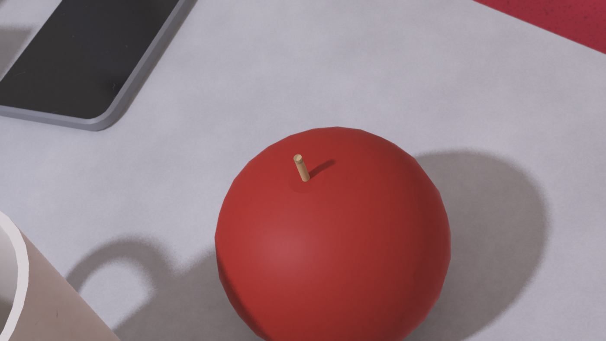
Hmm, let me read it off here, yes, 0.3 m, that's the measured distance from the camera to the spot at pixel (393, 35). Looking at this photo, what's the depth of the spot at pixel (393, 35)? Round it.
0.3 m
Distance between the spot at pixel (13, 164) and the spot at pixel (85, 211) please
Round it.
0.04 m
